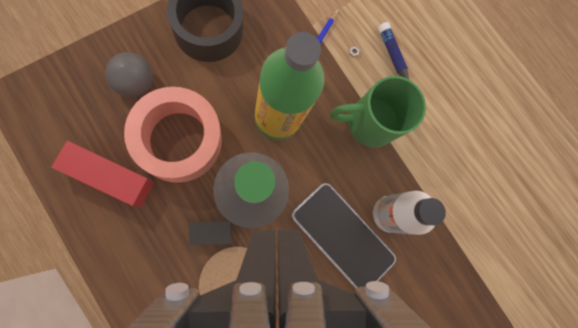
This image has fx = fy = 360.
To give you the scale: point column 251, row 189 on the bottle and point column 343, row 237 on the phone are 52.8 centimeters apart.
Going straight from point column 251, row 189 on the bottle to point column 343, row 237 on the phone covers 52.8 centimeters.
